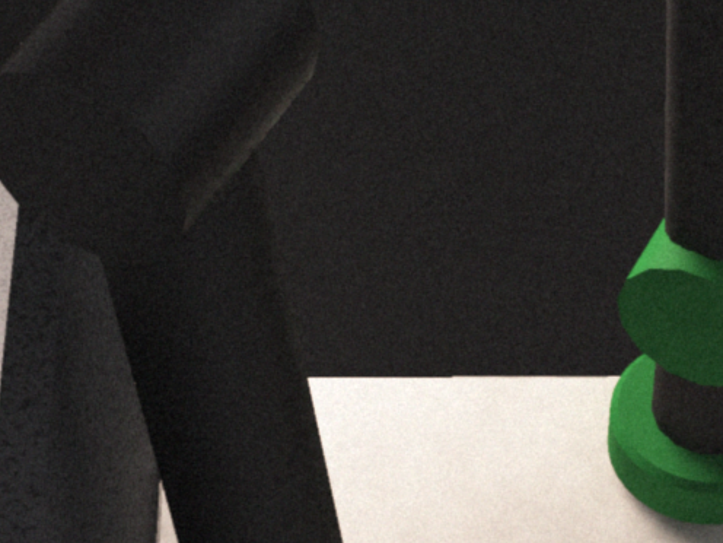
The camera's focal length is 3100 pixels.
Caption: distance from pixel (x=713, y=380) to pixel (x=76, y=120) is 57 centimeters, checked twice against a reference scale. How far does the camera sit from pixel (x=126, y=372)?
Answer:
148.1 centimeters.
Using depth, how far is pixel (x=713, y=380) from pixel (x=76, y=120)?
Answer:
57 centimeters.
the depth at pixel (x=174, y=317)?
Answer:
113.2 centimeters.
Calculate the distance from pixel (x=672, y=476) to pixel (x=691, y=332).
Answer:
10.9 centimeters.
